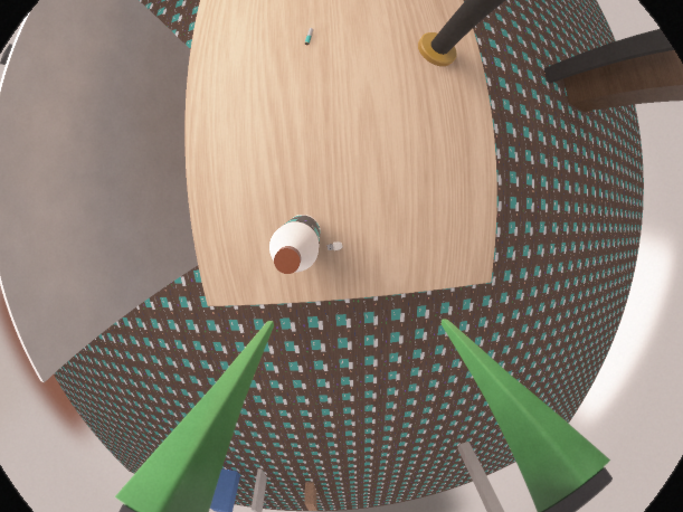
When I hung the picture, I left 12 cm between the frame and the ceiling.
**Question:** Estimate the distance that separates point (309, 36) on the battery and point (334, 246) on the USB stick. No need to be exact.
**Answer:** 45 cm.

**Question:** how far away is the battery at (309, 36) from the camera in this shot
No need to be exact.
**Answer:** 36 cm.

